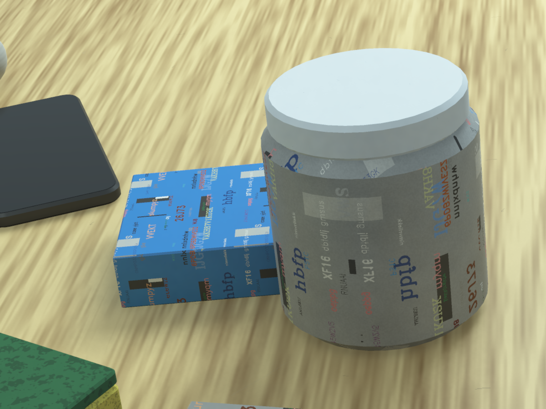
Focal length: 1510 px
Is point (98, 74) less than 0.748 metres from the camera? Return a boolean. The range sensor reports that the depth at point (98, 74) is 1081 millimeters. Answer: false
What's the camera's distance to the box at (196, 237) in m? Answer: about 0.777 metres
